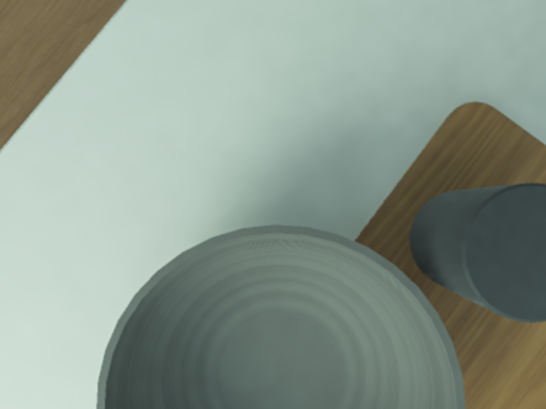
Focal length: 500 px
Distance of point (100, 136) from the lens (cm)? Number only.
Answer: 22.5
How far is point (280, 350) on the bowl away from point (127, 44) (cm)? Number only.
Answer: 15
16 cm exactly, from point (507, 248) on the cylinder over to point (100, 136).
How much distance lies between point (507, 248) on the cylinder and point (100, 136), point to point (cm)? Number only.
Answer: 16
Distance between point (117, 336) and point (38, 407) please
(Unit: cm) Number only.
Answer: 7.6
